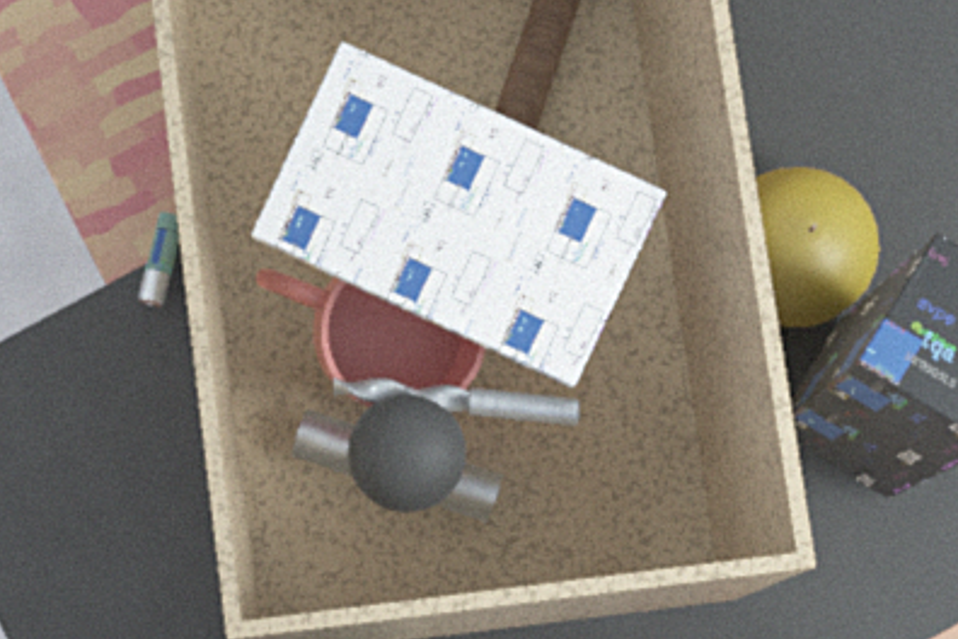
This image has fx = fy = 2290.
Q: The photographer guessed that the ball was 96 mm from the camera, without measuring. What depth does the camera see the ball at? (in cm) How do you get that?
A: Actual size ≈ 5.5 cm
Endpoints: (349, 453), (465, 453)
Size in the image = 465 - 349 = 116 px
Distance = focal length × actual size / size in the image = 2290 × 5.5 / 116 = 108.6 cm
